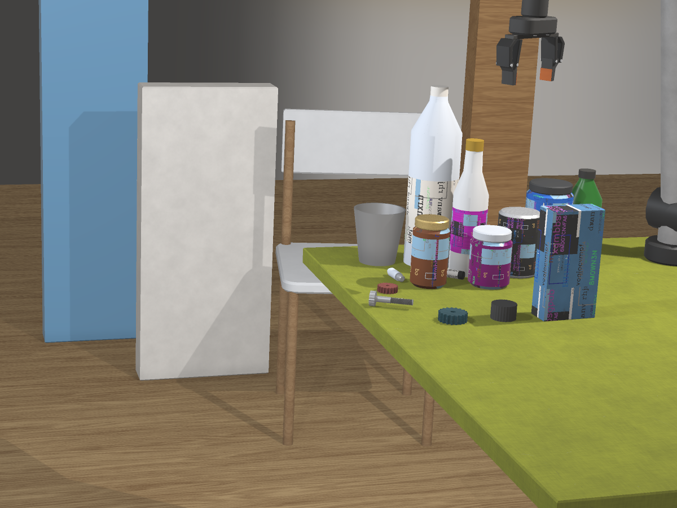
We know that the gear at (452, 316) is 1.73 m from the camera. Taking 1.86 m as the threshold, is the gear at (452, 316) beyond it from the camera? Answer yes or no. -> no
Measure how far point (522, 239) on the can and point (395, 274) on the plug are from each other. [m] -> 0.19 m
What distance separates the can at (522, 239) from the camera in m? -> 1.94 m
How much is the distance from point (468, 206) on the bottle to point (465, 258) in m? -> 0.08 m
